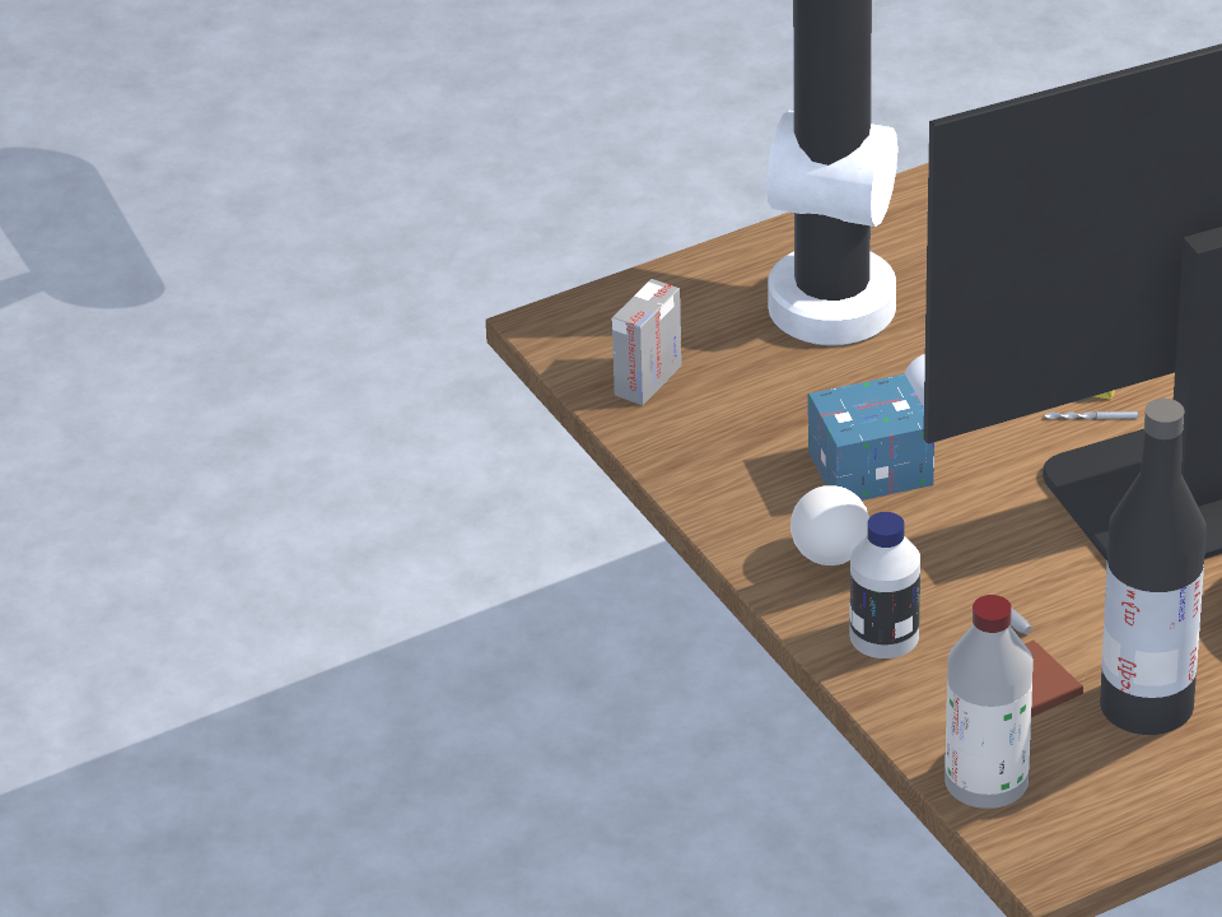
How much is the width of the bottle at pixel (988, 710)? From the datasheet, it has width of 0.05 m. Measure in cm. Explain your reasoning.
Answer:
Real span = 5.0 cm (given)
So the width is 5.0 cm.
